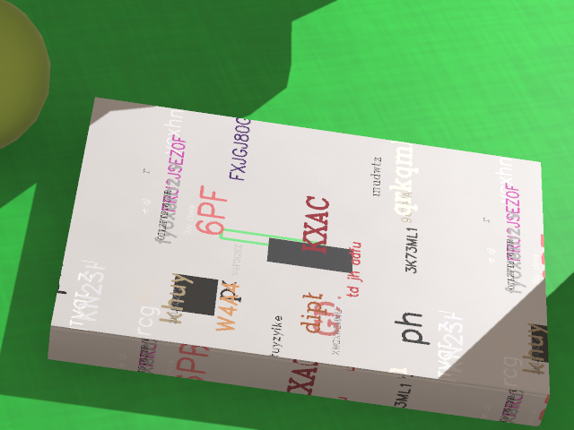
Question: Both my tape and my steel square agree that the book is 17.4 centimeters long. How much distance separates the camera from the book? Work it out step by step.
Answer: Physical span = 17.4 cm (your figure)
Endpoints: (70, 227), (545, 295)
Span in the image = sqrt((545 - 70)^2 + (295 - 227)^2) = 480 px
Focal length: about 2050 px
Depth = focal length * physical span / span in the image = 2050 * 17.4 / 480 = 74.3 cm
